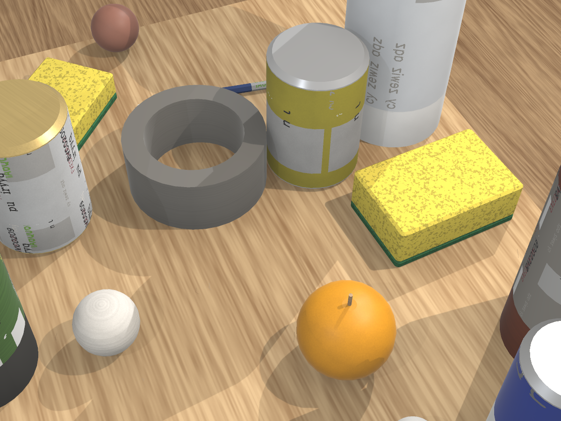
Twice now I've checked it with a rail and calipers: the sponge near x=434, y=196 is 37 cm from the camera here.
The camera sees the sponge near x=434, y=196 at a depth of 37 cm.
